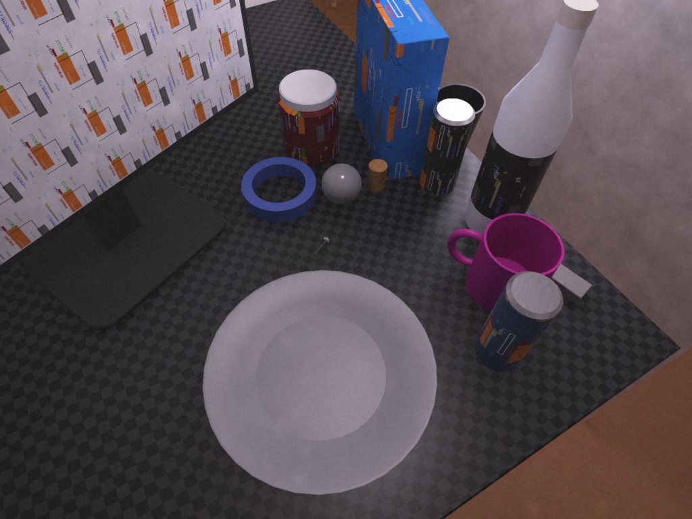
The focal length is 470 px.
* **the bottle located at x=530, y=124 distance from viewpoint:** 19 inches
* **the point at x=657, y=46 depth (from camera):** 29 inches
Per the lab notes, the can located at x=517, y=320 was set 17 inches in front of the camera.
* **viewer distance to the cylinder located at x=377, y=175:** 26 inches
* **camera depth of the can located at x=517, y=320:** 17 inches
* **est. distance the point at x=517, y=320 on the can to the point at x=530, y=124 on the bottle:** 8 inches
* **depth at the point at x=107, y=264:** 23 inches
